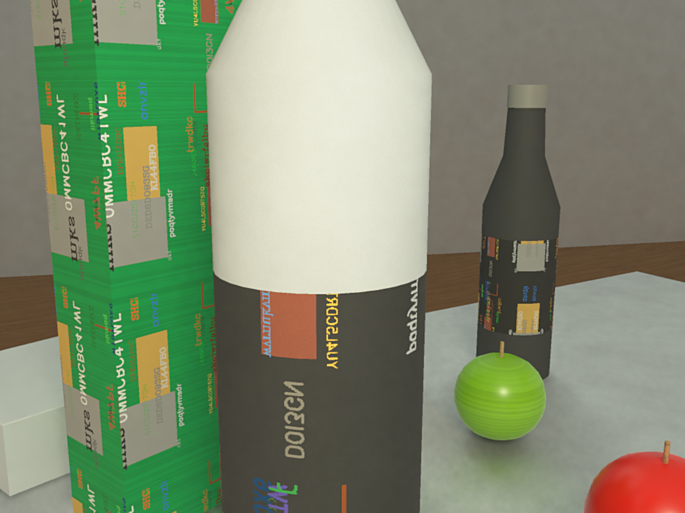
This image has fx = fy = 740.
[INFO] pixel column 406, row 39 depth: 27.2 centimeters
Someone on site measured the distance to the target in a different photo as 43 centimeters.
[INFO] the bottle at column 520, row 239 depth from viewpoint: 56.6 centimeters
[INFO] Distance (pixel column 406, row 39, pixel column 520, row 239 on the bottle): 32.1 centimeters
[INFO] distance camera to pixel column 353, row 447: 28.3 centimeters
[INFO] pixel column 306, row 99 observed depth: 25.3 centimeters
